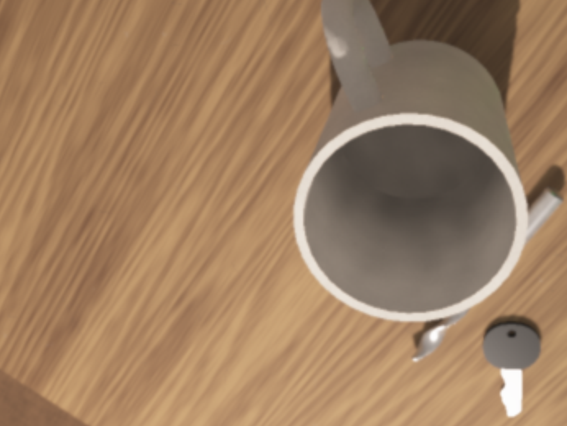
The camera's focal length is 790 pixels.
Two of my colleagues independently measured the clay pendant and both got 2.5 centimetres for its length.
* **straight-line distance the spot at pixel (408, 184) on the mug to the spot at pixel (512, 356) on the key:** 9.7 centimetres
